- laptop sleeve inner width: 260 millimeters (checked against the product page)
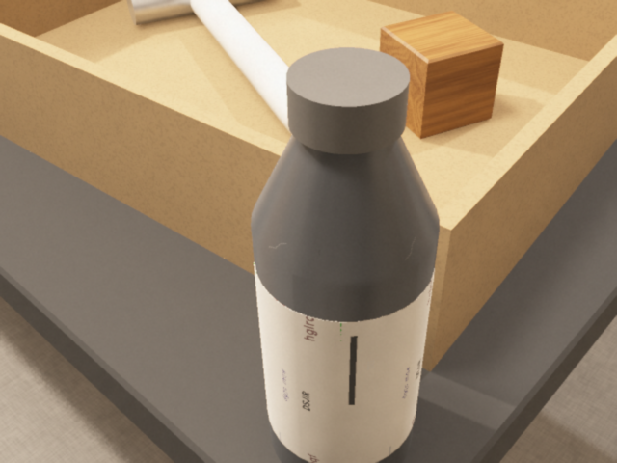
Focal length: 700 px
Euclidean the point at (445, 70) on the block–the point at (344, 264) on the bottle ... 237 millimeters.
